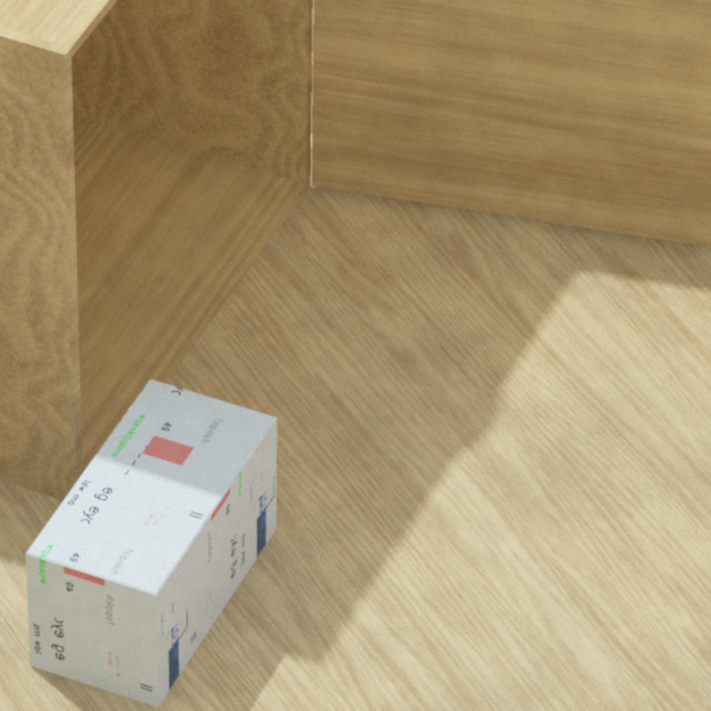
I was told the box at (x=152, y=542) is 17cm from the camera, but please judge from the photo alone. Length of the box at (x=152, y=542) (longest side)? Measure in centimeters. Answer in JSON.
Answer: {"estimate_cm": 14}
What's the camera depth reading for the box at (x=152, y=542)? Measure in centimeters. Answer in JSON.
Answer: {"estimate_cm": 224}
